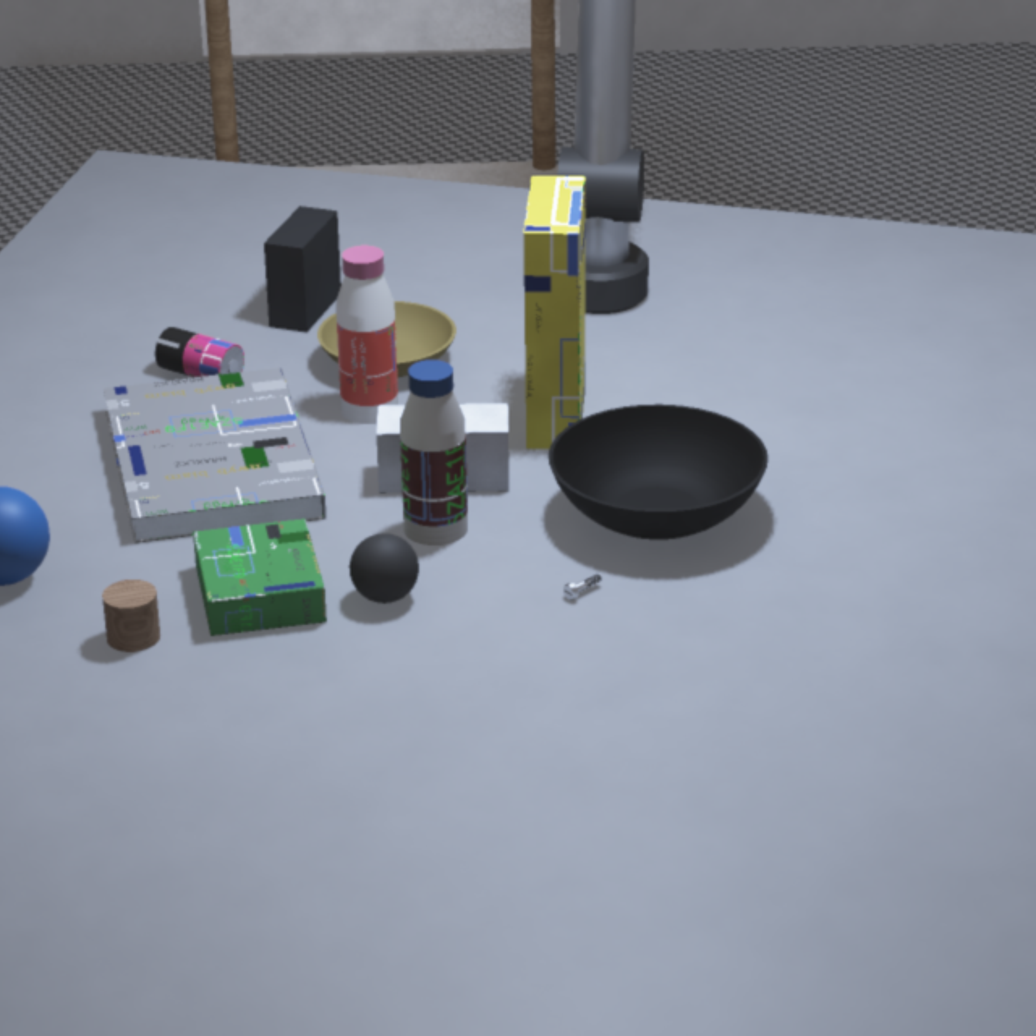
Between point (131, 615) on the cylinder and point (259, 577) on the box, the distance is 0.09 meters.
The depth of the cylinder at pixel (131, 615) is 1.85 meters.
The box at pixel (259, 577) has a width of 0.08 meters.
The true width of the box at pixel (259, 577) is 0.08 meters.
